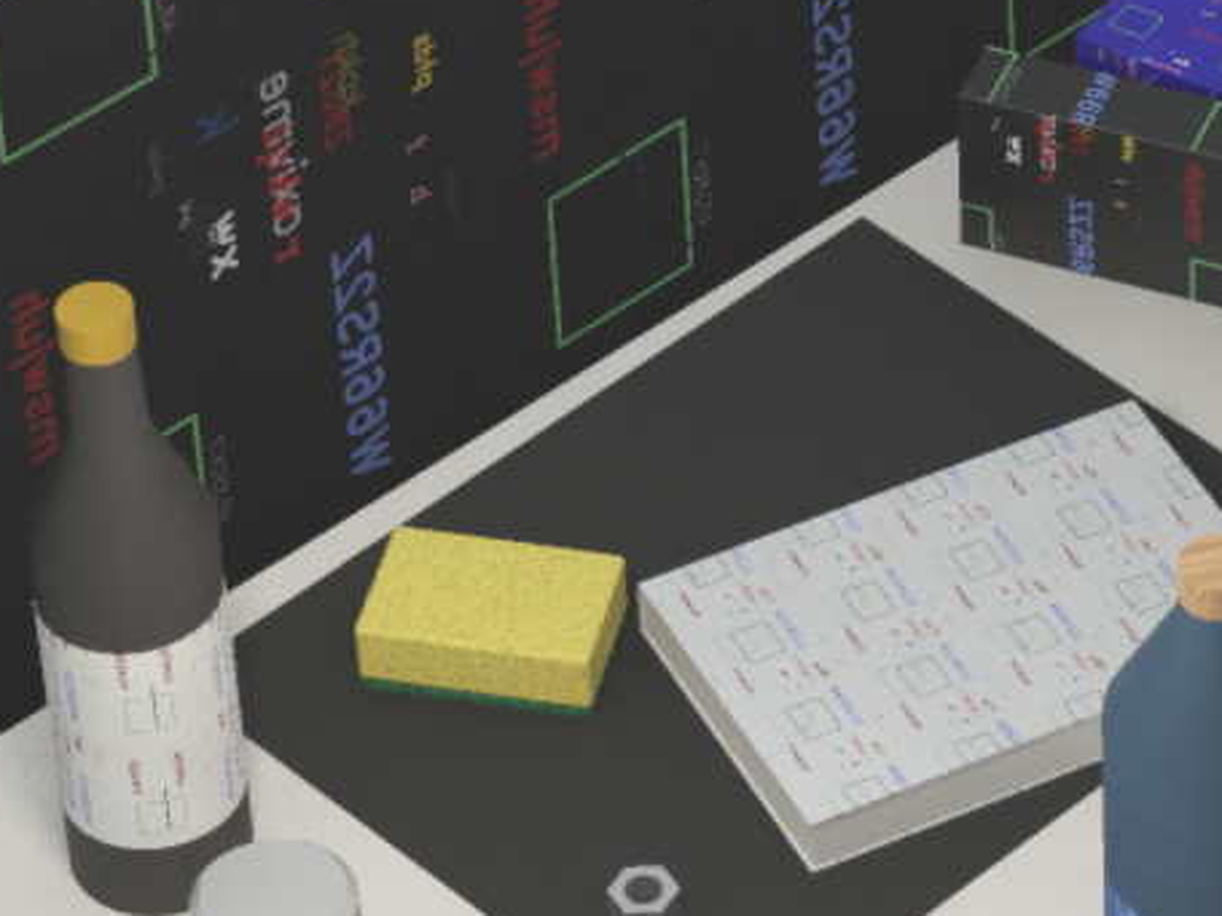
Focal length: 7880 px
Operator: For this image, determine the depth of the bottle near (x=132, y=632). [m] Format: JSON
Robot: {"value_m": 3.11}
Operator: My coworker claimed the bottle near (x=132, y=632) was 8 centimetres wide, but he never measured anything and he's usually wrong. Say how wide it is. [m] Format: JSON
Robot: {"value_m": 0.07}
